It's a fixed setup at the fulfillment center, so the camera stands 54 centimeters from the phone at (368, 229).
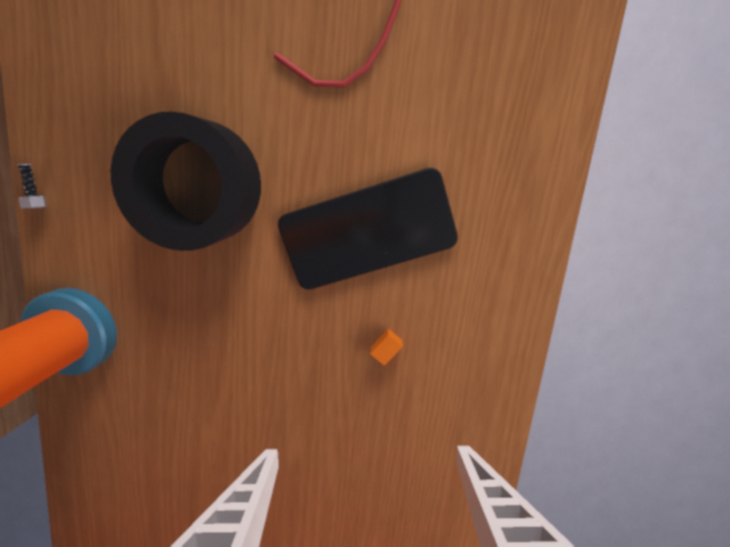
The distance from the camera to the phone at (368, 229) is 54 centimeters.
